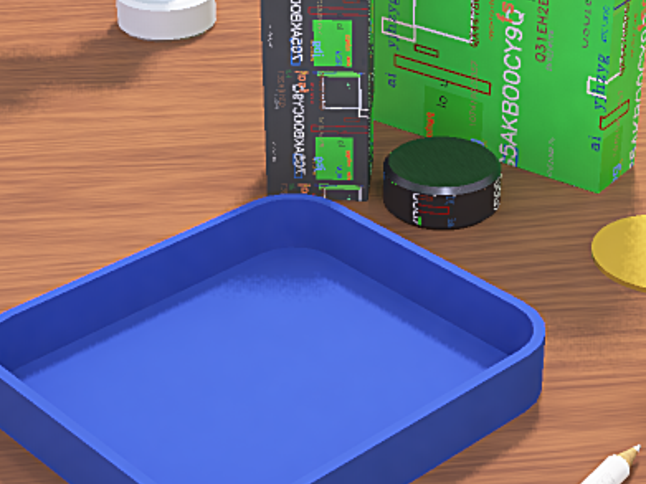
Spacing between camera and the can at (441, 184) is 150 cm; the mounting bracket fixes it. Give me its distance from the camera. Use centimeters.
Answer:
150 cm
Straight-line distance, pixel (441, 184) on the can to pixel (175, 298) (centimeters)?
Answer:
26.3 cm
